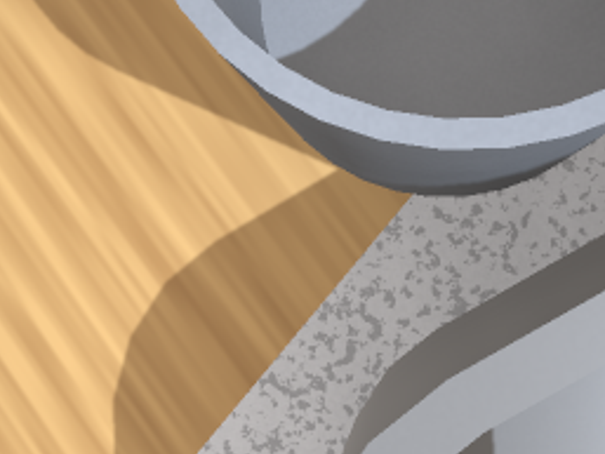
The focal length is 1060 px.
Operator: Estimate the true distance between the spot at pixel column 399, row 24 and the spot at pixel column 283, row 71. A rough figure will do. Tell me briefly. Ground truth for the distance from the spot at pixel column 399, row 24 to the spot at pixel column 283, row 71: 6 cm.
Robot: 6 cm, as you mentioned.
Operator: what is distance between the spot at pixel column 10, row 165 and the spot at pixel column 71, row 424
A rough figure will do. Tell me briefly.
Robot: It comes to 4 cm.
